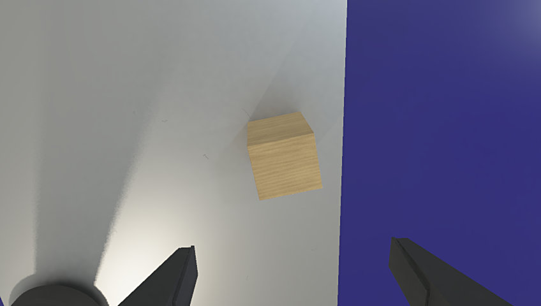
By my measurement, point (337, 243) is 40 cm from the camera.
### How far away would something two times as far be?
80 cm

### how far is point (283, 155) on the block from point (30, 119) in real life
about 25.9 cm

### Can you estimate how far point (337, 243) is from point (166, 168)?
about 22.1 cm

